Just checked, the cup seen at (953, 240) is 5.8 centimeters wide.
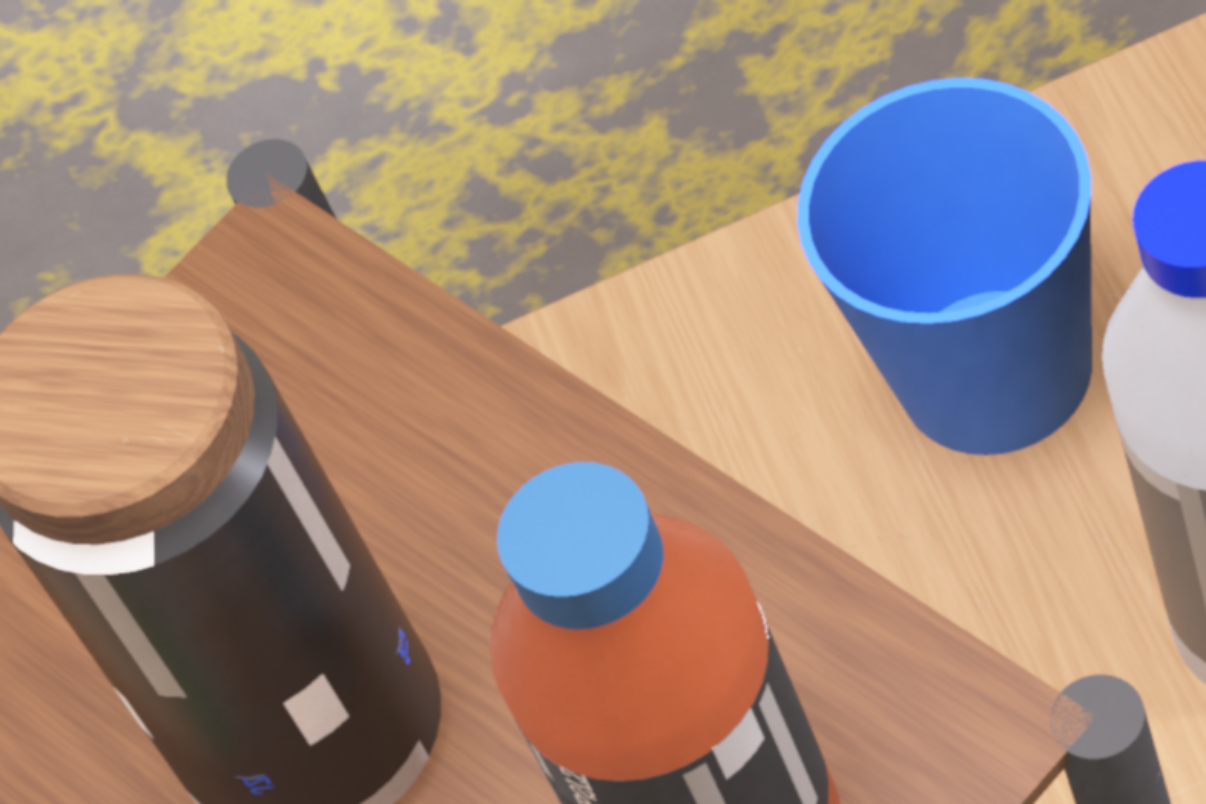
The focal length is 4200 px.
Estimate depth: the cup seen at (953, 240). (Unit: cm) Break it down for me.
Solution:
Real size: about 5.8 cm (your figure)
Edge pixels: (814, 269), (1090, 265)
Size in the image = sqrt((1090 - 814)^2 + (269 - 265)^2) = 276 px
Depth = focal length * real size / size in the image = 4200 * 5.8 / 276 = 88.3 cm
